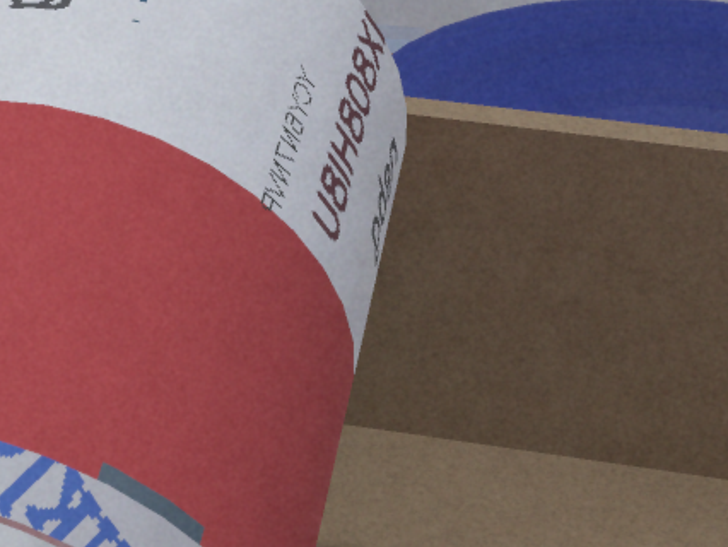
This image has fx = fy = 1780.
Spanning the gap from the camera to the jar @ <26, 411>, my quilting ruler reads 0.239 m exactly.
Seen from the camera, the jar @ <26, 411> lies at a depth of 0.239 m.
